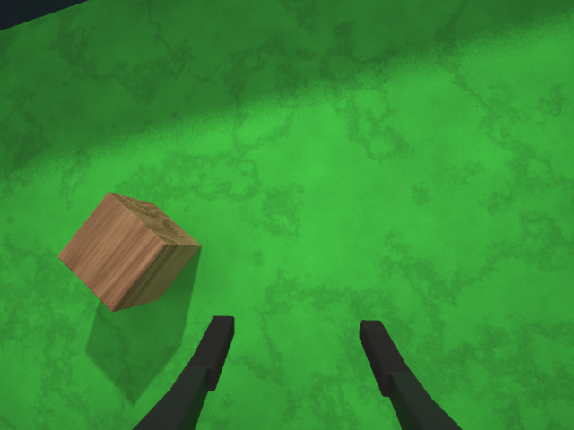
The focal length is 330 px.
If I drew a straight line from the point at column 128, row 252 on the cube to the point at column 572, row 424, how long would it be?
Estimated: 219 mm.
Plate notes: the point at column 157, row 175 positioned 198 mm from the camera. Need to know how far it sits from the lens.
That's given as 198 mm.
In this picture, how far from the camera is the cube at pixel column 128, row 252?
It's 152 mm away.
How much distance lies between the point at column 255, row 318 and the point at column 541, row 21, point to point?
It comes to 220 mm.
